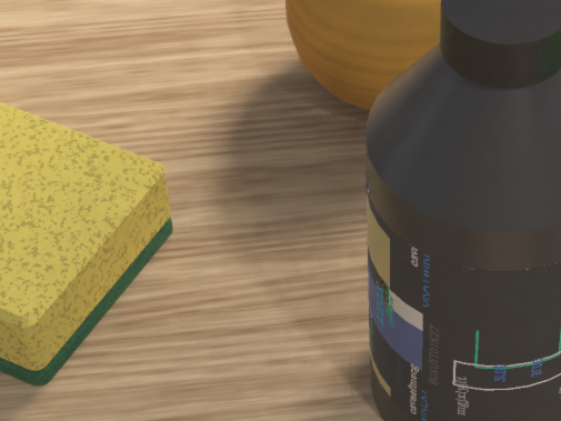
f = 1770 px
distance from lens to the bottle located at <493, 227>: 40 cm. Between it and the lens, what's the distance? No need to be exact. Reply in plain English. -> The bottle located at <493, 227> has a depth from the camera of 40 cm.
